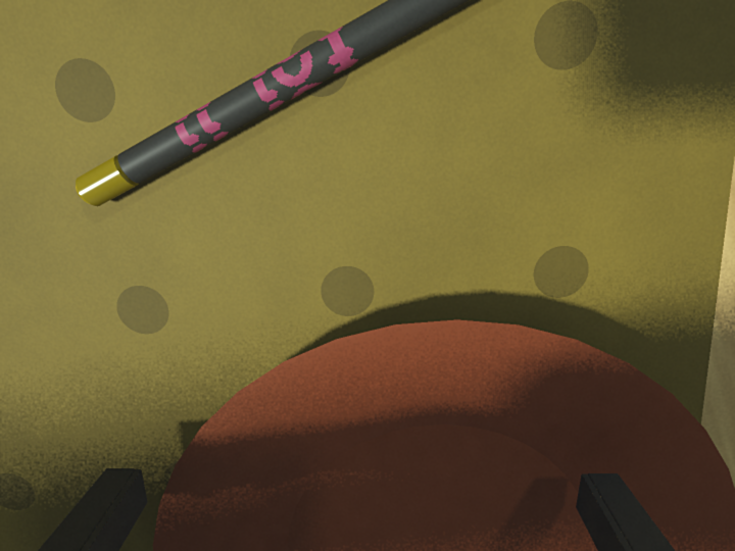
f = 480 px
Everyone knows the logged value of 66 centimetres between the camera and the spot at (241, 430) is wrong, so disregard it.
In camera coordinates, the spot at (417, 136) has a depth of 10 centimetres.
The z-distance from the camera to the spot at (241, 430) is 11 centimetres.
